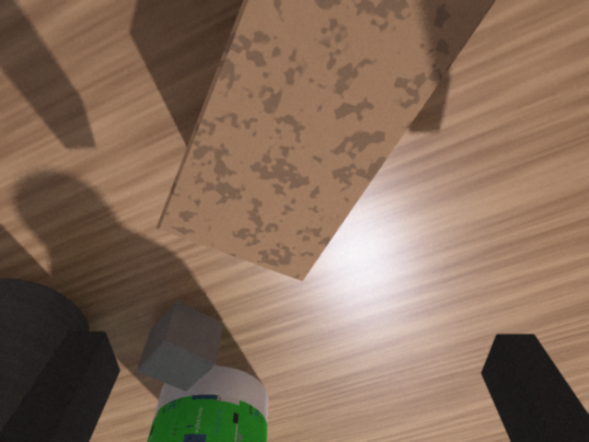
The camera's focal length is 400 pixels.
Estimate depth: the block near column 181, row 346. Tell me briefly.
The camera is 0.151 m from the block near column 181, row 346.
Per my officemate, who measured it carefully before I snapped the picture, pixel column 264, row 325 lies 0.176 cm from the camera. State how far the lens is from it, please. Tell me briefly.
It looks closer to 0.176 m, so I'd double-check that 0.176 cm.
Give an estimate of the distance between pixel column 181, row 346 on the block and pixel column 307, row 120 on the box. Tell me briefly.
0.107 m
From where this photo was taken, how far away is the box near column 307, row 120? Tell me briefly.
The depth is 0.08 m.
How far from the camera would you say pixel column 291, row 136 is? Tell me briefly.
The camera is 0.082 m from pixel column 291, row 136.
